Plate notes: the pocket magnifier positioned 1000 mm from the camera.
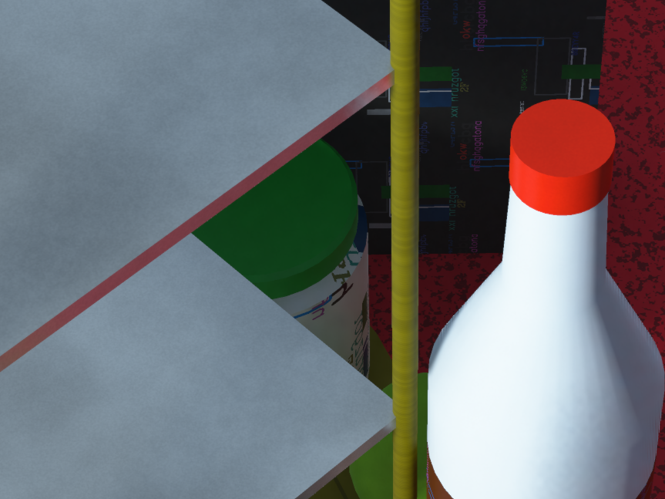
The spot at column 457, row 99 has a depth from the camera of 1034 mm.
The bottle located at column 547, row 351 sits 795 mm from the camera.
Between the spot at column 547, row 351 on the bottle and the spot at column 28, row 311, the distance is 192 mm.
